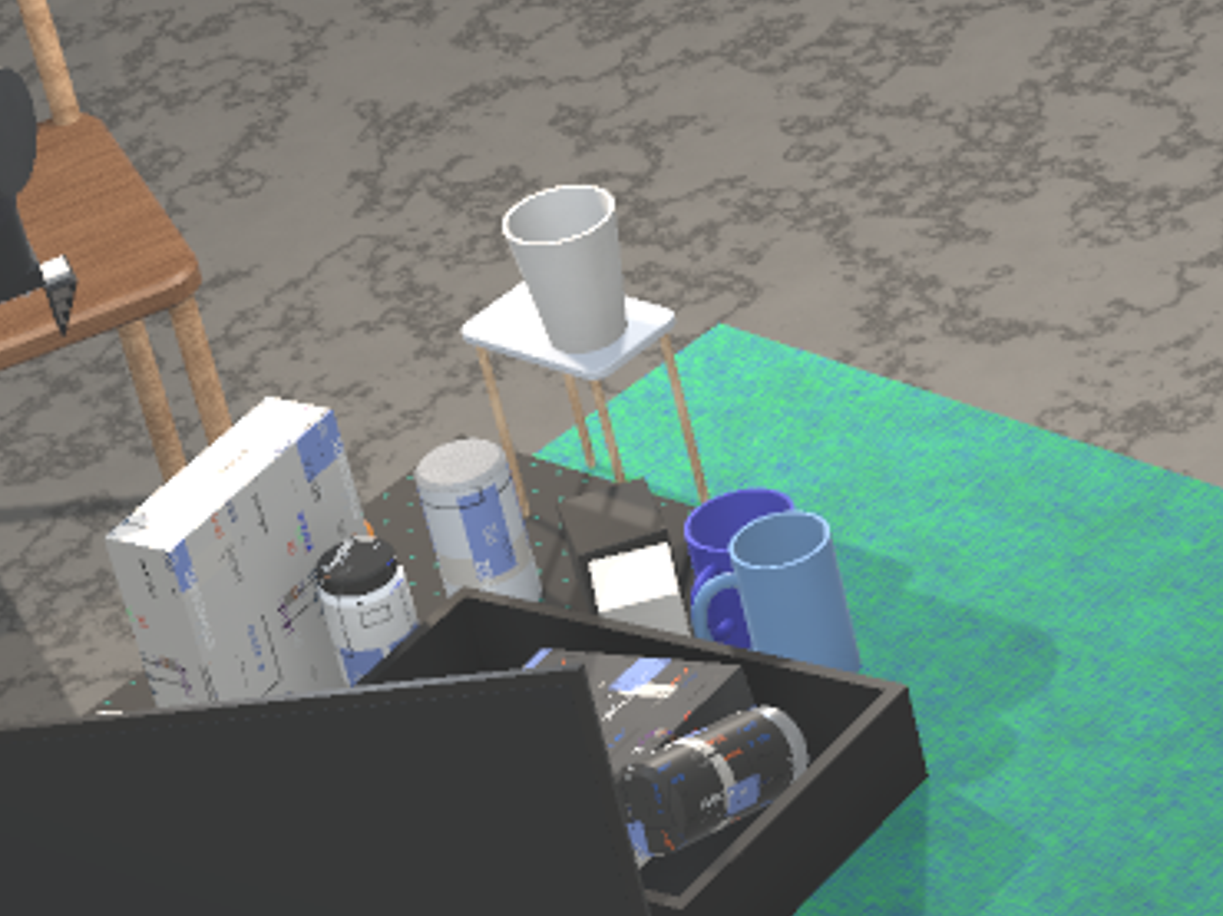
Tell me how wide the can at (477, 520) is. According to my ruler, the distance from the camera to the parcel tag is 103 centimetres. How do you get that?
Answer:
Depth ≈ 443.7 cm
Edges: (431, 538), (520, 514)
Apparent size = √((520 − 431)² + (538 − 514)²) = 92 px
Focal length ≈ 6310 px
True size = depth × apparent size / focal length = 443.7 × 92 / 6310 = 6.5 cm
